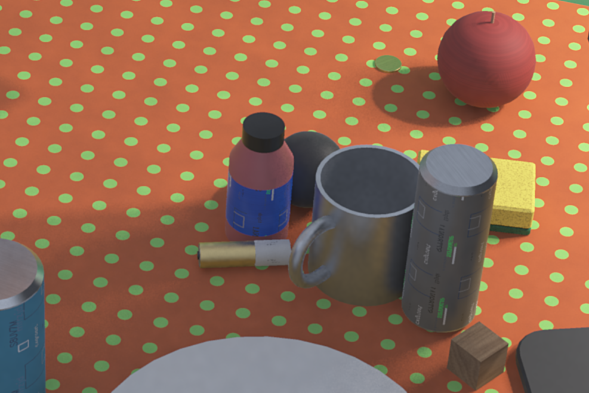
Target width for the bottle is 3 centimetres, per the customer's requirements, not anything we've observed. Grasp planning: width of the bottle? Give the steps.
Depth ≈ 149.4 cm
Endpoints: (227, 175), (292, 179)
Apparent span = √((292 - 227)² + (179 - 175)²) = 65 px
Focal length ≈ 2110 px
Actual span = depth · apparent span / focal length = 149.4 · 65 / 2110 = 4.6 cm
